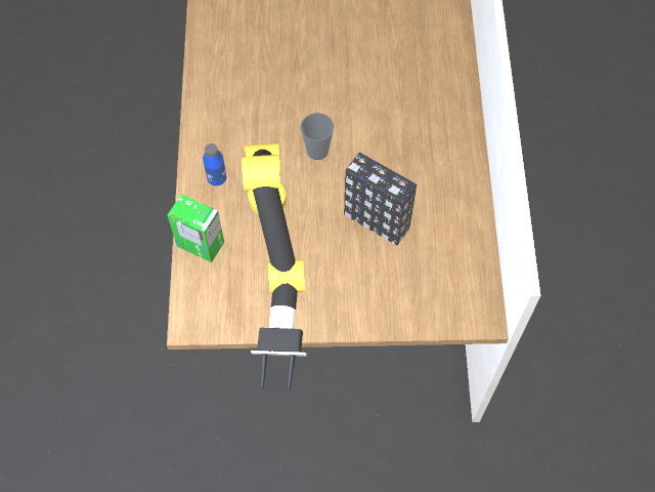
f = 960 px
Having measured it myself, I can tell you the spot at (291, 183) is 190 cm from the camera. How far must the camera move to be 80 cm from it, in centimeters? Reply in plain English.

Going by the figure you gave, it's 110 cm.

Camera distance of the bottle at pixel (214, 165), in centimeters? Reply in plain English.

That's 183 cm.

